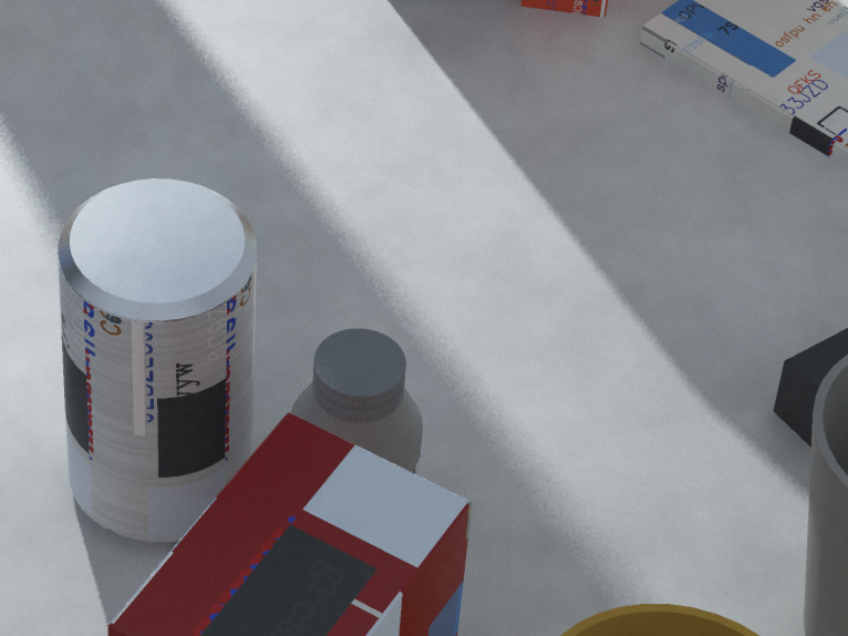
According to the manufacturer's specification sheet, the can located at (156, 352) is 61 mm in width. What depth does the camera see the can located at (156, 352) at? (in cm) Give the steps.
True size = 6.1 cm (given)
Endpoints: (63, 360), (254, 360)
Size in the image = 254 - 63 = 191 px
Focal length ~ 2760 px
Depth = focal length * true size / size in the image = 2760 * 6.1 / 191 = 88.1 cm
